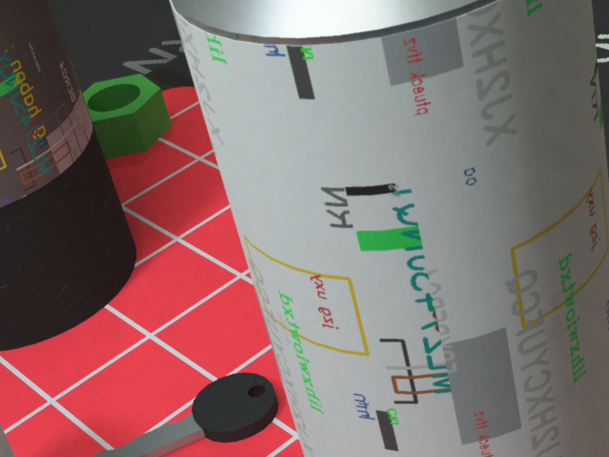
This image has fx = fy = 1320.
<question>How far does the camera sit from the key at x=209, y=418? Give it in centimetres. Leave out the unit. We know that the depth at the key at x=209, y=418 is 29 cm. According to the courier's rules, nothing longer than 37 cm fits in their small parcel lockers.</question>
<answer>29</answer>
